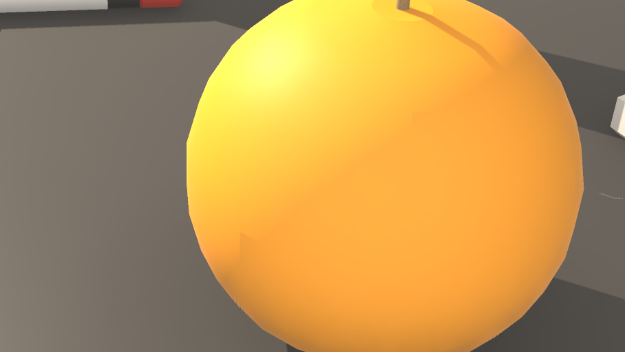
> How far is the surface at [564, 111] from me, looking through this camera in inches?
Approximately 7.7 inches.
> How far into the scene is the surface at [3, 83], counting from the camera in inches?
Depth: 12.2 inches.
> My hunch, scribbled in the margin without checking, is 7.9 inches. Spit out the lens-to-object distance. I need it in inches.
Maybe 12.2 inches.
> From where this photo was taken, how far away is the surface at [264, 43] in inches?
Around 7.7 inches.
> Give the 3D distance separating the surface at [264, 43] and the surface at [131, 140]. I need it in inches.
Approximately 4 inches.
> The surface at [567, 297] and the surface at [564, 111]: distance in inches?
I get 2.5 inches.
